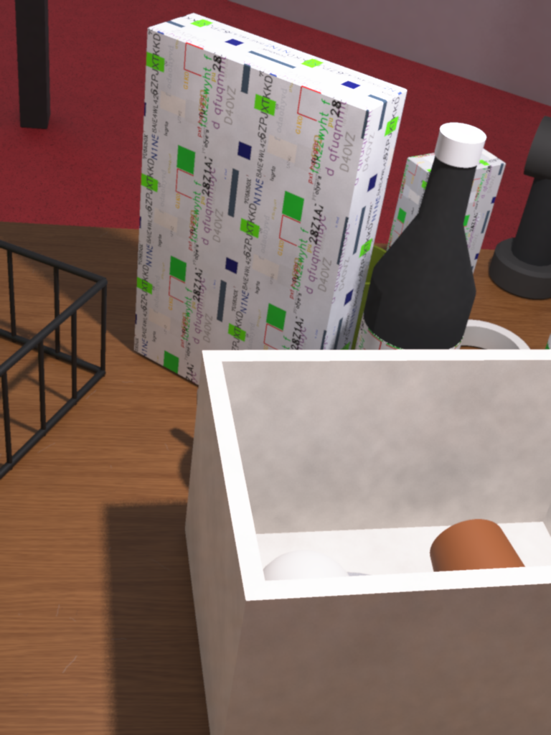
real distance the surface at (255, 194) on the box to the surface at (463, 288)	17 centimeters
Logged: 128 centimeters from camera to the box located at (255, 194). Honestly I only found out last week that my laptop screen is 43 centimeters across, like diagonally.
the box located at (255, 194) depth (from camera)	128 centimeters
